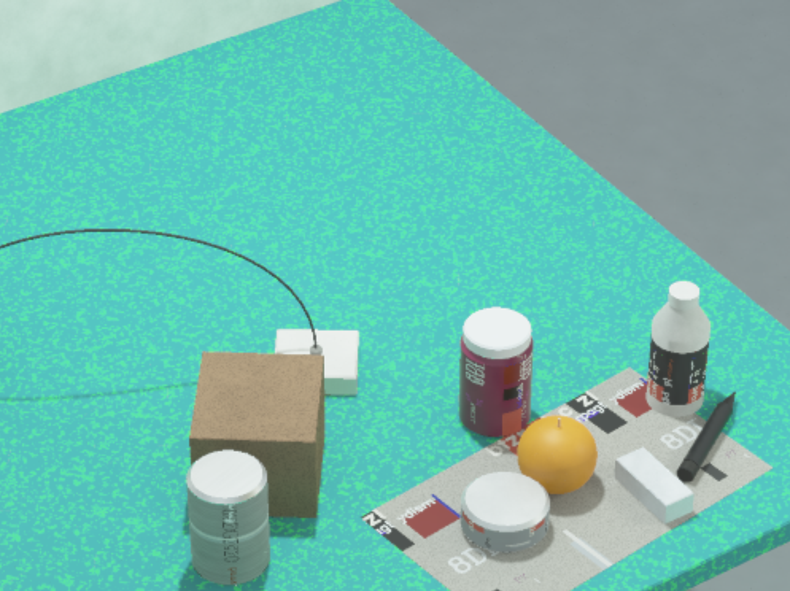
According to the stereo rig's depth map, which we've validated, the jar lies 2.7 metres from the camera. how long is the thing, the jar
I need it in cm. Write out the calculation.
Depth ≈ 270.0 cm (as stated)
Edge pixels: (496, 309), (496, 436)
Size in the image = 436 − 309 = 127 px
Focal length ≈ 2730 px
Actual size = depth × size in the image ÷ focal length = 270.0 × 127 ÷ 2730 = 12.6 cm
